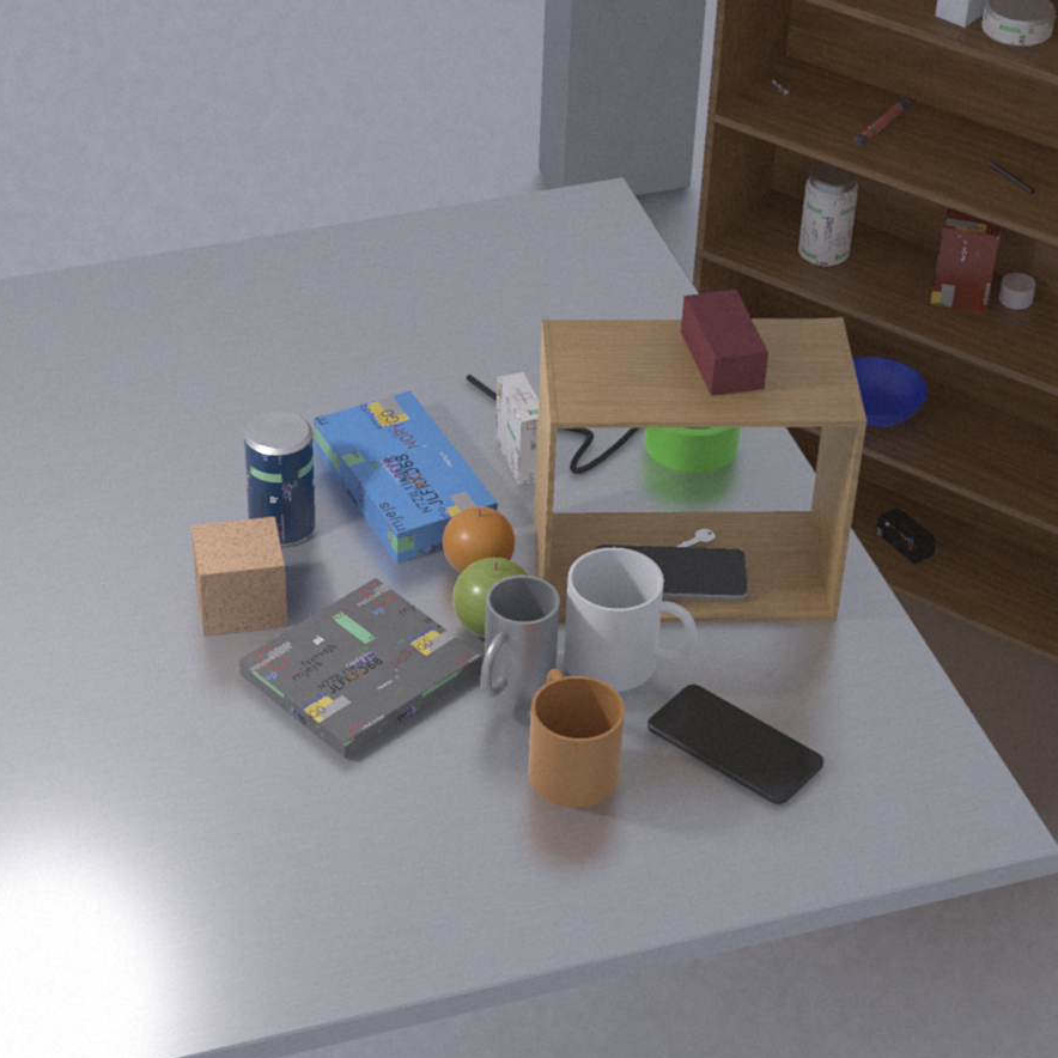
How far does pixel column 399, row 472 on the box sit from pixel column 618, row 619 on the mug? 1.1 ft
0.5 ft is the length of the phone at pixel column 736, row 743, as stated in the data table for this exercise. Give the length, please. 0.5 ft
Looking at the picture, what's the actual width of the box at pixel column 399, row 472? 0.4 ft
